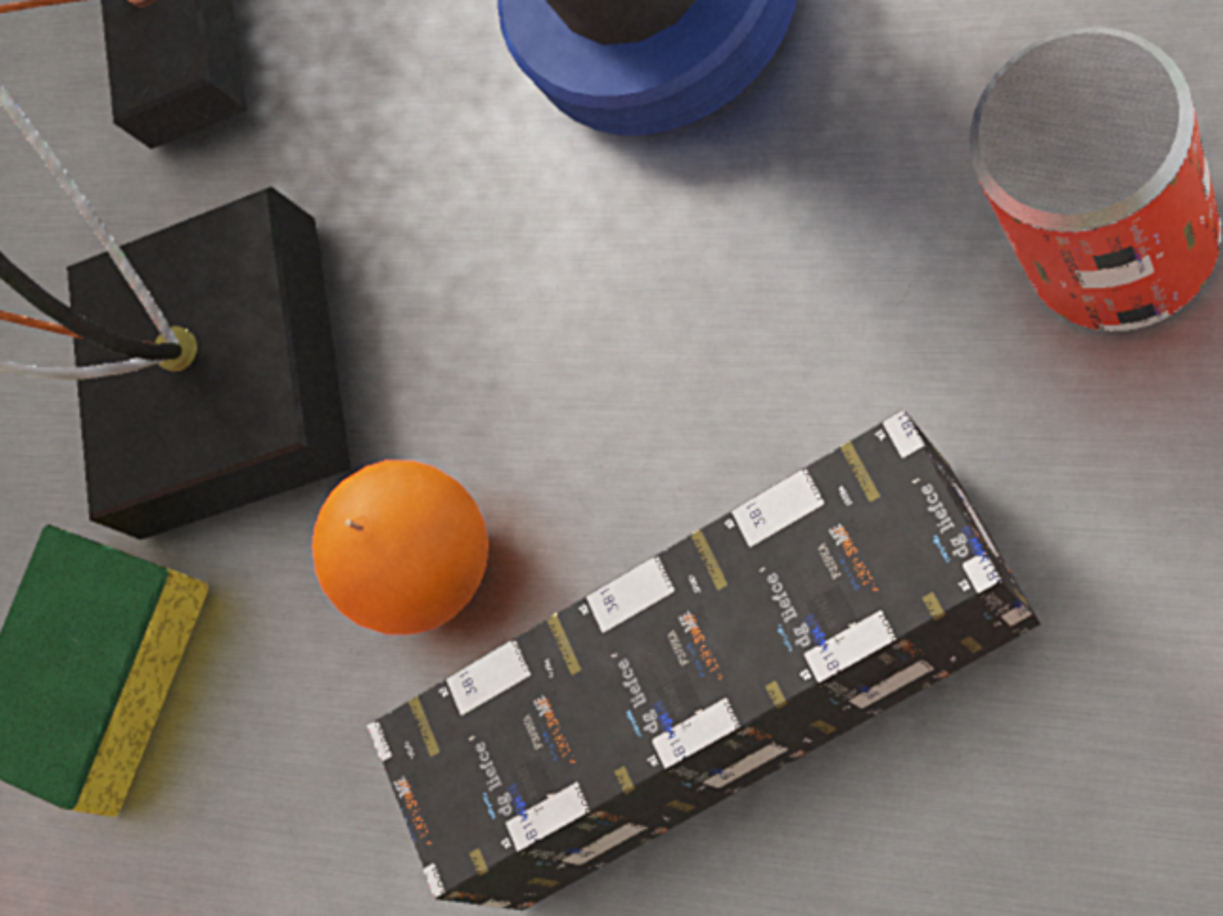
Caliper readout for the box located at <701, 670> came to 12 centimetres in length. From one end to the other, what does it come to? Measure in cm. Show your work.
True span = 12.0 cm, as given
There's nothing to calculate: the length is 12.0 cm.
